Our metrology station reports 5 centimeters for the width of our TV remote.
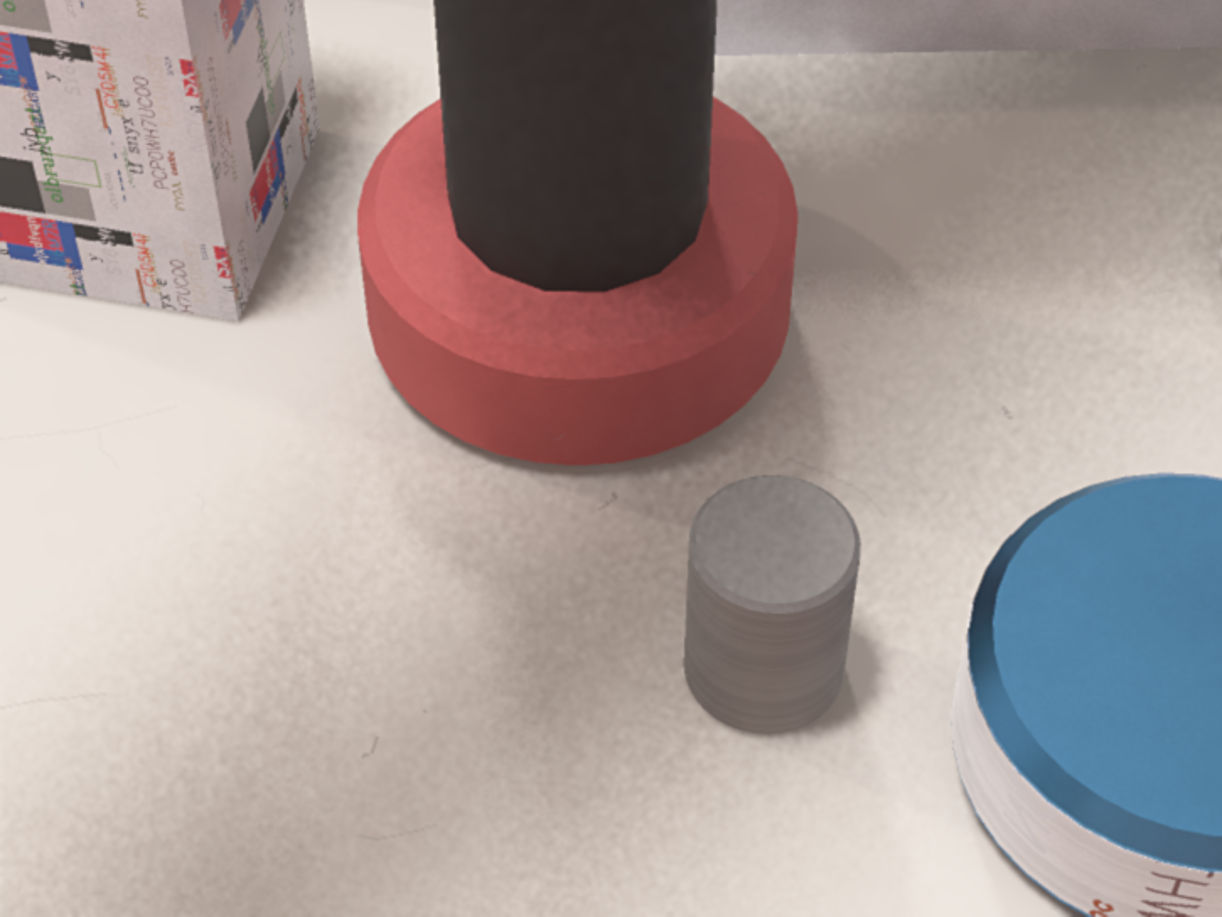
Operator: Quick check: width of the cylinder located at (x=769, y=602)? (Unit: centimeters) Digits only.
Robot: 3
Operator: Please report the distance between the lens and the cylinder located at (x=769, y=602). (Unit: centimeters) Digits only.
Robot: 42.1
